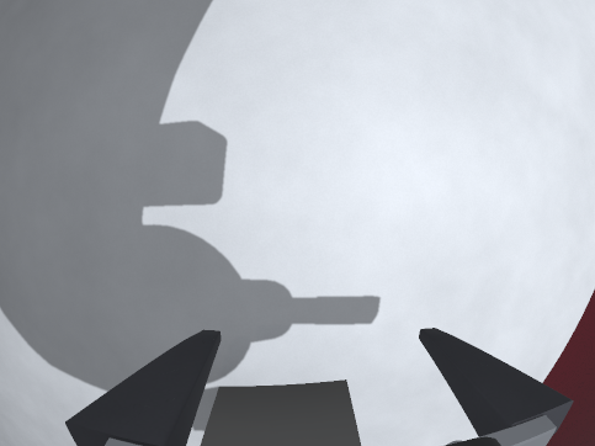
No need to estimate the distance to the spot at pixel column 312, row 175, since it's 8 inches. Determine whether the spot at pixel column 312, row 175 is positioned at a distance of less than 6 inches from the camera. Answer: No
